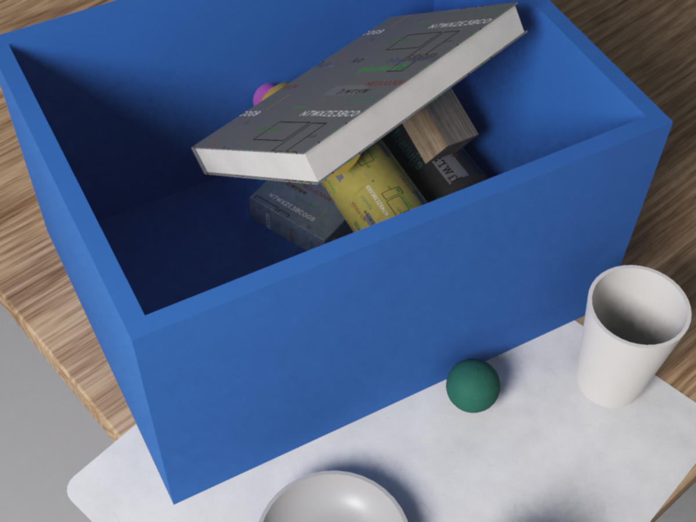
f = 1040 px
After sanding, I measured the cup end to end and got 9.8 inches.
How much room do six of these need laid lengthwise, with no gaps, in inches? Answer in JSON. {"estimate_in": 58.8}
